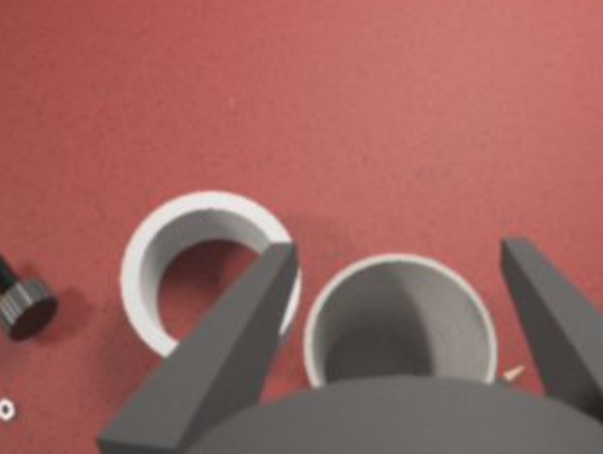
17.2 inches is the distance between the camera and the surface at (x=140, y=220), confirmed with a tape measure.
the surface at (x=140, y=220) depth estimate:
17.2 inches
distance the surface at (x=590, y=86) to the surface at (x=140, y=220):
18 inches
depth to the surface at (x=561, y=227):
17.8 inches
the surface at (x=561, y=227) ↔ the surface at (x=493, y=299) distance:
3.8 inches
